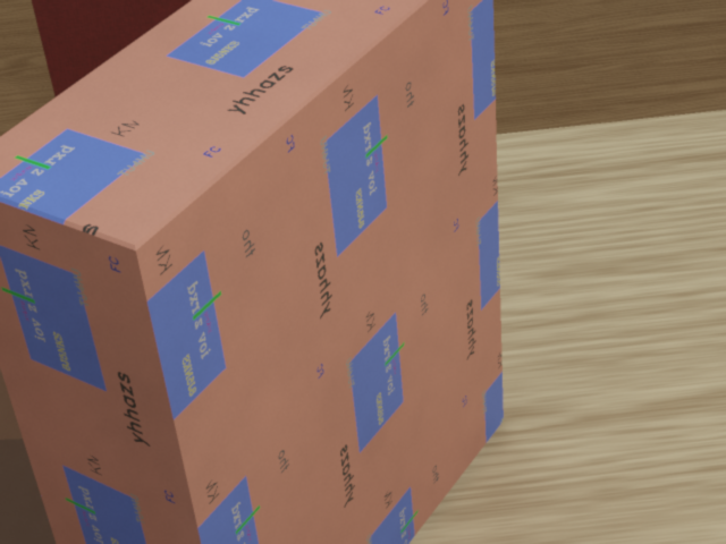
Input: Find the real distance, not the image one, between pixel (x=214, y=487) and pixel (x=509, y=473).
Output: 17 cm
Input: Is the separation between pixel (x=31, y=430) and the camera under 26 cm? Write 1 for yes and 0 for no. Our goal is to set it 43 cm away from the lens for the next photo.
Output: 0
